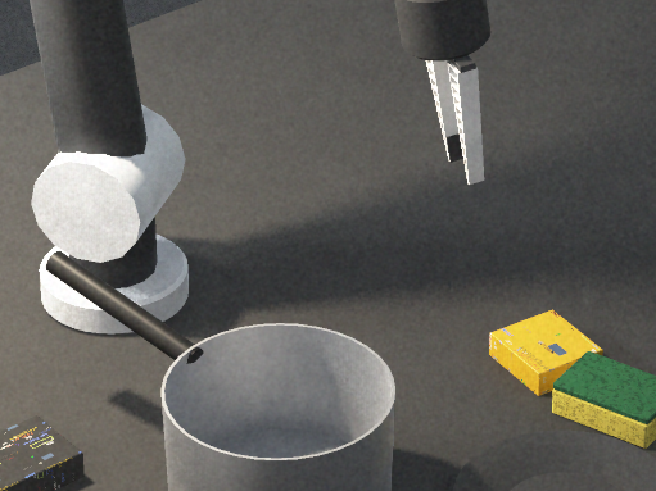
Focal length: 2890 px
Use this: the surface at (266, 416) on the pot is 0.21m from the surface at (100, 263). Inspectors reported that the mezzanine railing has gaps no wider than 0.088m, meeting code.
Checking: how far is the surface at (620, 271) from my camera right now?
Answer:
2.41m
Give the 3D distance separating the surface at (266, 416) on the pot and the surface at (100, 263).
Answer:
0.21m
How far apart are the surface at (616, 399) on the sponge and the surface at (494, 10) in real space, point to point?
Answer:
0.68m
